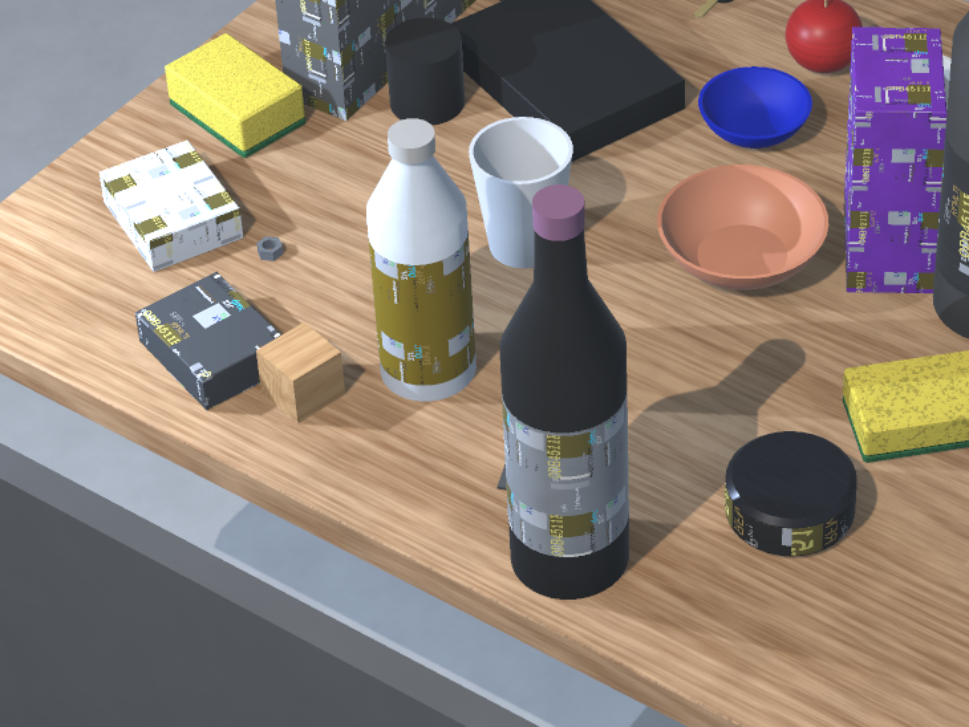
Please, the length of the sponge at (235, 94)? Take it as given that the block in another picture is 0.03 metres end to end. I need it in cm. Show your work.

Distance from the camera ≈ 219.8 cm
Opposite edges: (184, 57), (288, 133)
Size in the image = √((288 − 184)² + (133 − 57)²) = 129 px
Focal length ≈ 2950 px
Real size = distance from the camera × size in the image / focal length = 219.8 × 129 / 2950 = 9.6 cm
